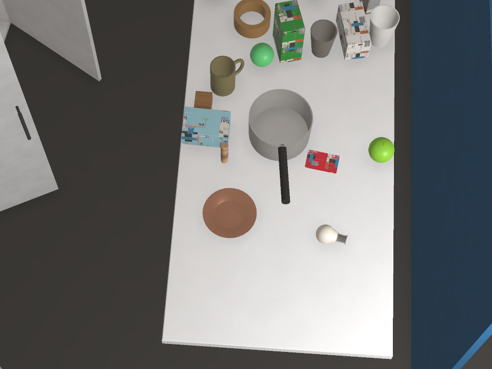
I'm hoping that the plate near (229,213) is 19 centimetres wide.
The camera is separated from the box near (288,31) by 271 centimetres.
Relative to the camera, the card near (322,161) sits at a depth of 274 centimetres.
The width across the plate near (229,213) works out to 14 centimetres.
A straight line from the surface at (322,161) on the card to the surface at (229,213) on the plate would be 29 centimetres long.
